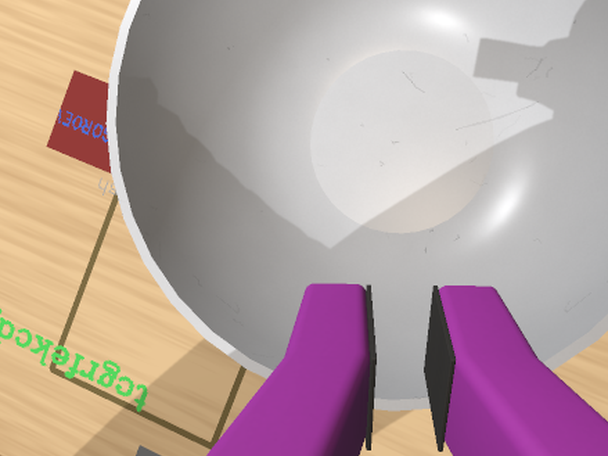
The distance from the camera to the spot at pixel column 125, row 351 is 25.1cm.
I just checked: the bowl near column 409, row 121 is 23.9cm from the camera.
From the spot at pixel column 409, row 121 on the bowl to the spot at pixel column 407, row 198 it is 3cm.
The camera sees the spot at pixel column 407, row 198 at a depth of 23.8cm.
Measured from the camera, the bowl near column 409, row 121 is 23.9cm away.
